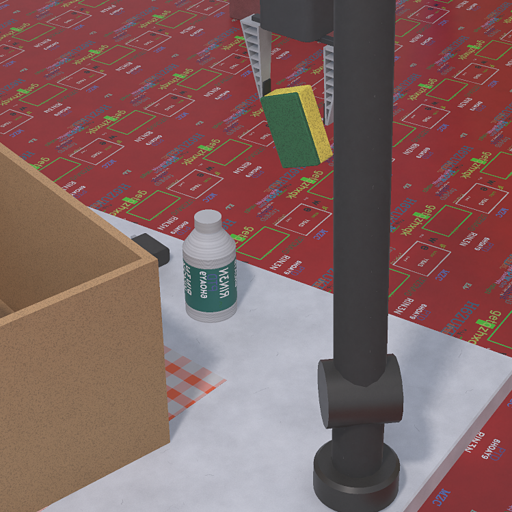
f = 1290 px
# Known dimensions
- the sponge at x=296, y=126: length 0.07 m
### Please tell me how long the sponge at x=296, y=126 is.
0.07 m

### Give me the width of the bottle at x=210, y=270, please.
0.05 m

